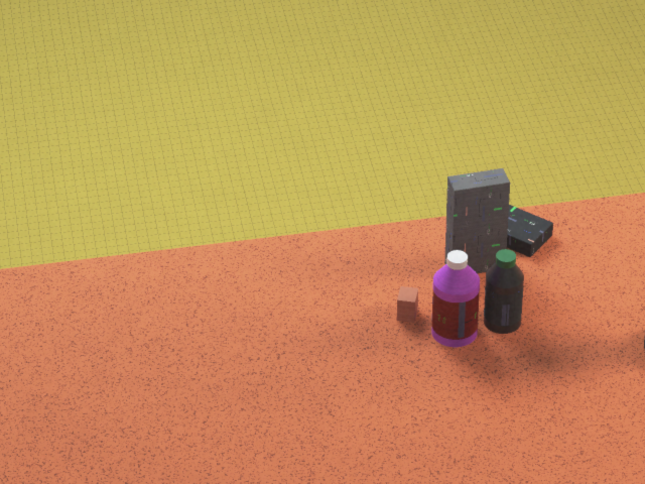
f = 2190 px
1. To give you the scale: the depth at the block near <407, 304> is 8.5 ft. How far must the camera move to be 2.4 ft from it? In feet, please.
Going by the figure you gave, it's 6.1 ft.
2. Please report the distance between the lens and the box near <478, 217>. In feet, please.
8.6 ft from the camera.
